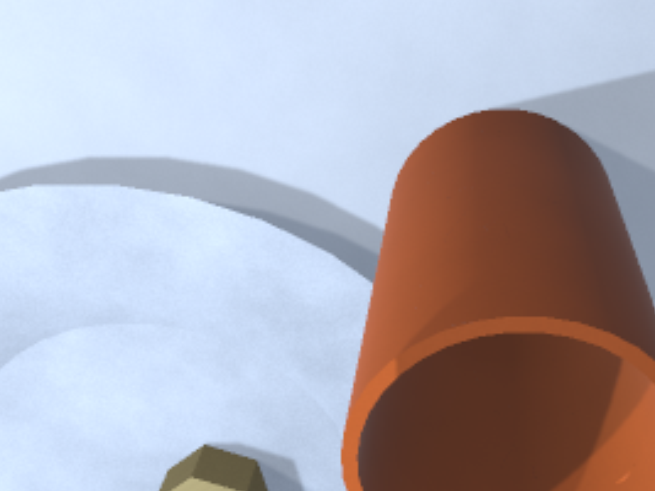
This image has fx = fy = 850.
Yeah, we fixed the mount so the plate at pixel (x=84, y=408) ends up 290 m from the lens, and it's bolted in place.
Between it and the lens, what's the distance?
It looks closer to 294 millimetres, so I'd double-check that 290 m.
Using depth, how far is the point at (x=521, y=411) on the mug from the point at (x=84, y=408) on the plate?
154 millimetres.
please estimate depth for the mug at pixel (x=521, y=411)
211 millimetres.
